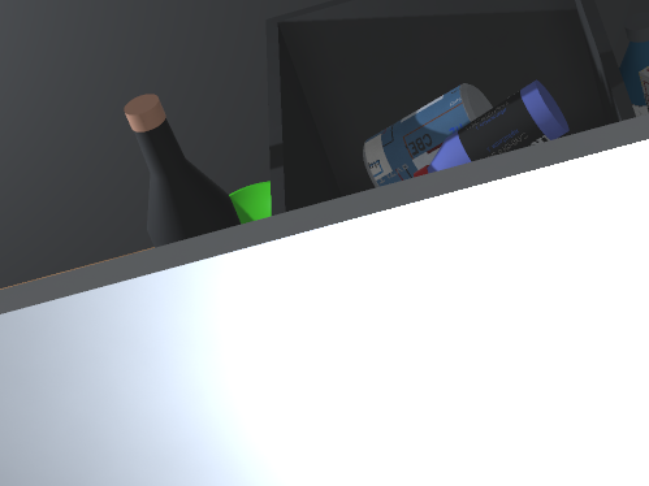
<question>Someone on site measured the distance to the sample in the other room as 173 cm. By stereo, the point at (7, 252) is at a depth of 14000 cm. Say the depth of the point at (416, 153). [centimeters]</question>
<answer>152 cm</answer>
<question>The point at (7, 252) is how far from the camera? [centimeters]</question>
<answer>I think there's been a mix-up: it looks like 207 cm, not 14000 cm.</answer>
